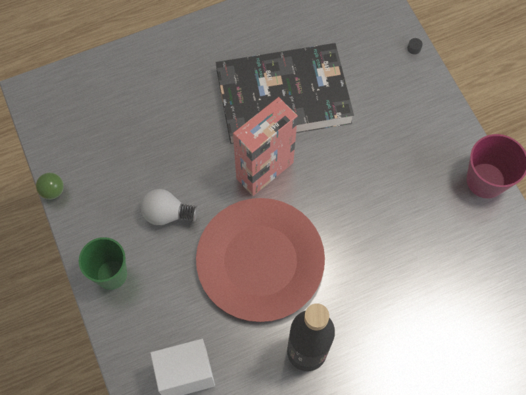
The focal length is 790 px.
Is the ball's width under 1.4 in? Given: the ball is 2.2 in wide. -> no
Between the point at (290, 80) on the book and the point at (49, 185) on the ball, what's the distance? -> approximately 22.9 in
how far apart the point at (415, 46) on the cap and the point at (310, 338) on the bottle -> approximately 31.9 in
